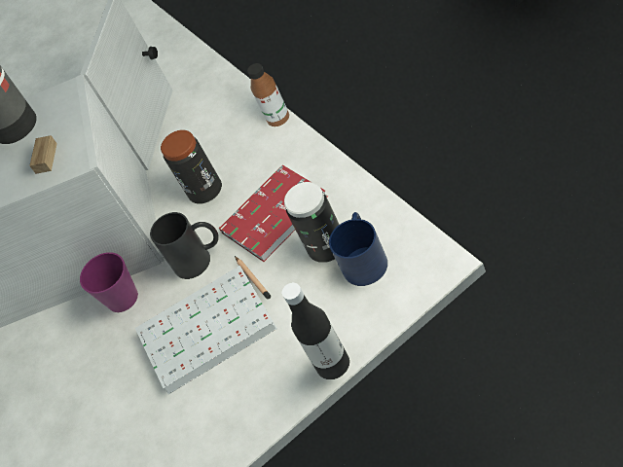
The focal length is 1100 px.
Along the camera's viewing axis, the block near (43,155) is 1.92 m out.
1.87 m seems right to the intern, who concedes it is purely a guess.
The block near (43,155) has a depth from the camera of 1.92 m.
